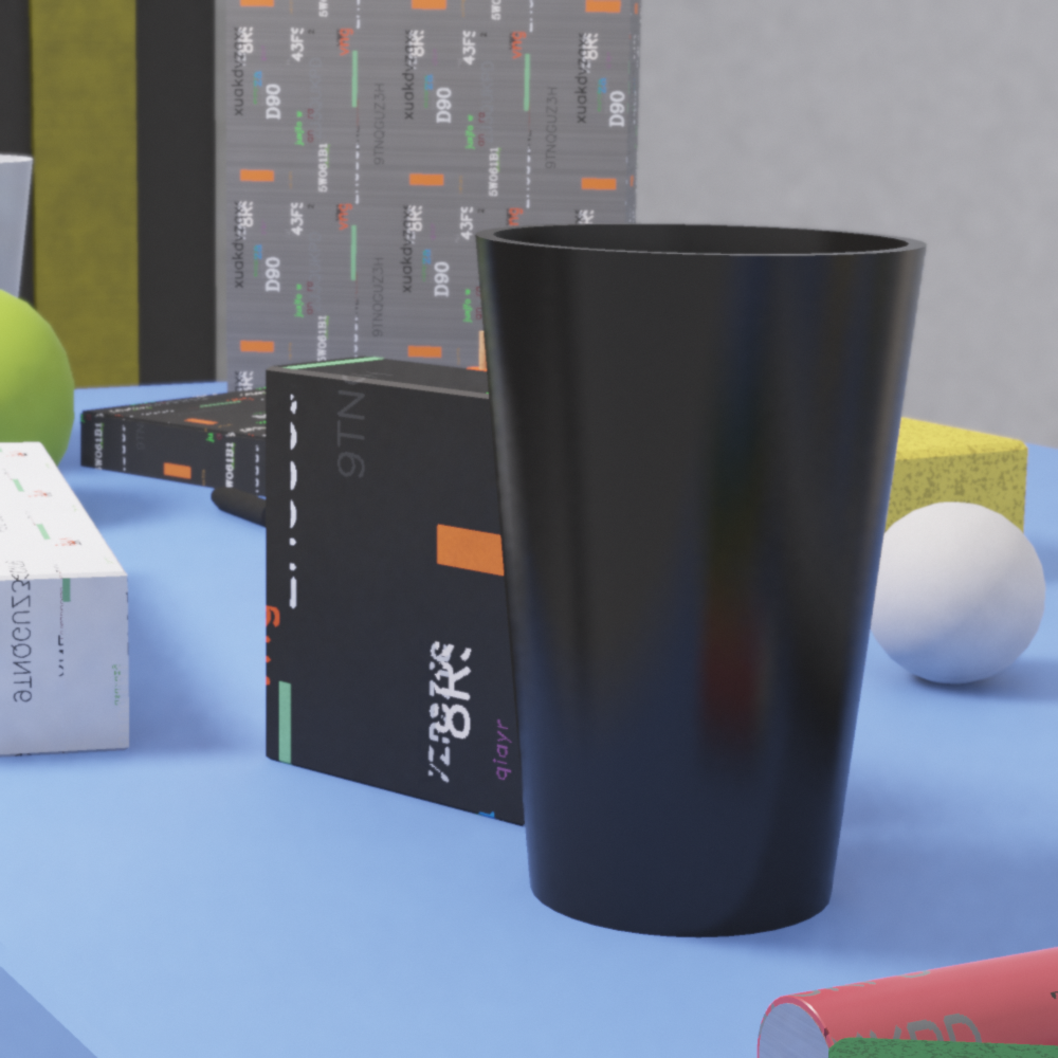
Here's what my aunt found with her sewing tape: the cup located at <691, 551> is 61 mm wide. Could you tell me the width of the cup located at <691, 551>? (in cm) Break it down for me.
True span = 6.1 cm (as stated)
So the width is 6.1 cm.
